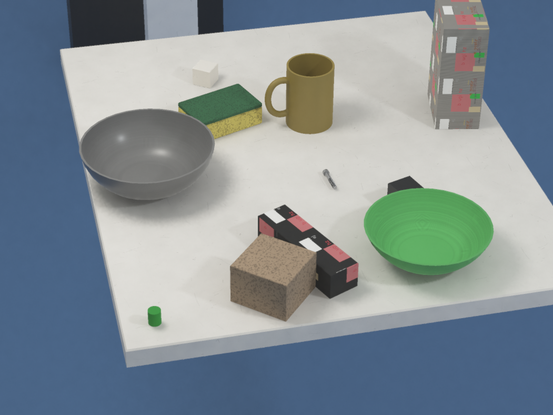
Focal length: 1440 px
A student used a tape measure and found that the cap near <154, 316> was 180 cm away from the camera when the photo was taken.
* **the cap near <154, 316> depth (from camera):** 180 cm
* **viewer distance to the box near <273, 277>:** 180 cm
